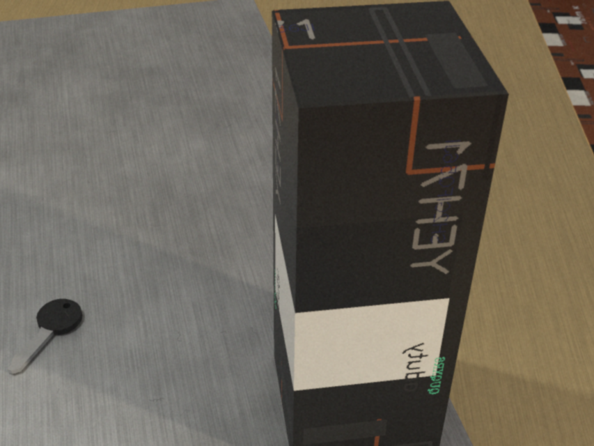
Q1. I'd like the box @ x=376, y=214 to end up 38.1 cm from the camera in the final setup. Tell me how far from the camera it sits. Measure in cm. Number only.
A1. 29.1

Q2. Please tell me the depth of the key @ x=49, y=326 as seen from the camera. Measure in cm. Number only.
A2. 43.7

